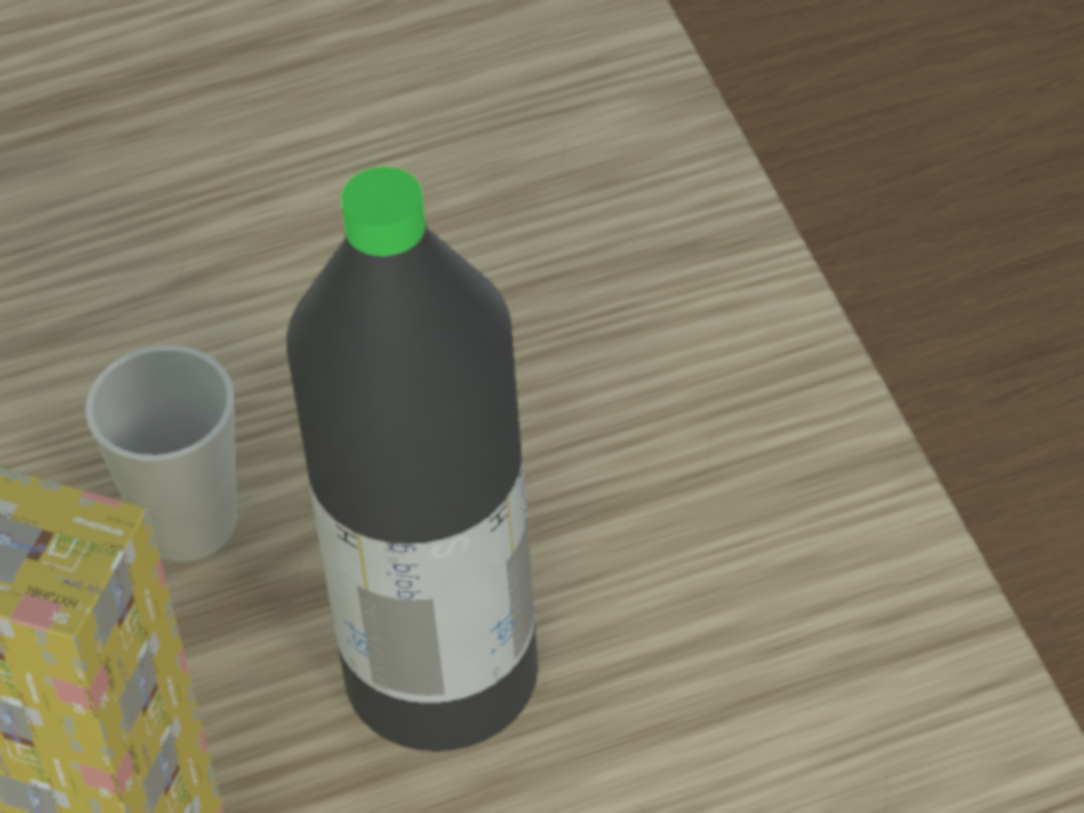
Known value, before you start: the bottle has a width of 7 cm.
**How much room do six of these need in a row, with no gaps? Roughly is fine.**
42 cm

